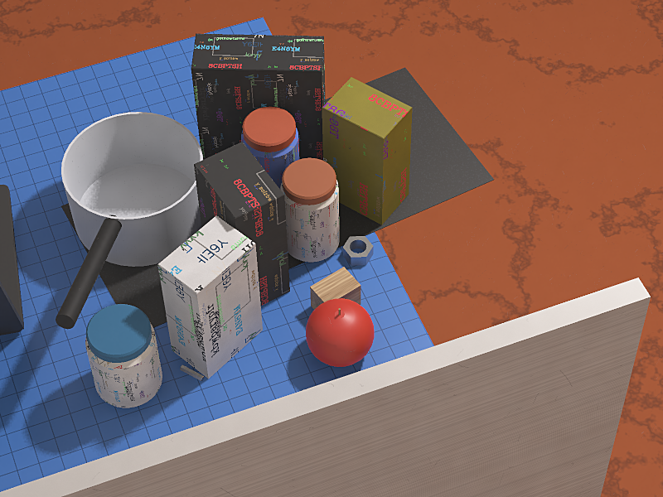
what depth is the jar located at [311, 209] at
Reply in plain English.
1.83 metres.
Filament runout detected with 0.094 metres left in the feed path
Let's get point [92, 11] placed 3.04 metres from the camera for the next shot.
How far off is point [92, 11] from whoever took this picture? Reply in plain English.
It's roughly 3.21 metres from the lens.
